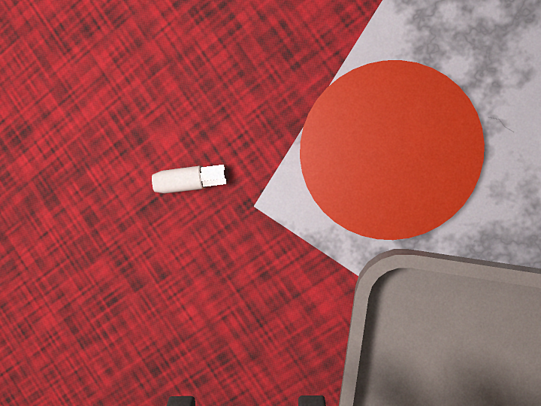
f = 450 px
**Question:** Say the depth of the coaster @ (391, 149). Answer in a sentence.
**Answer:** The depth of the coaster @ (391, 149) is 25.4 centimeters.

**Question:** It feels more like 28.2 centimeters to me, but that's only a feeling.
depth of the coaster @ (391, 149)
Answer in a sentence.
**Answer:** The z-distance from the camera to the coaster @ (391, 149) is 25.4 centimeters.

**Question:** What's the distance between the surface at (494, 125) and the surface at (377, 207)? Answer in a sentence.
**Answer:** As the crow flies, the surface at (494, 125) to the surface at (377, 207) is 7.7 centimeters.

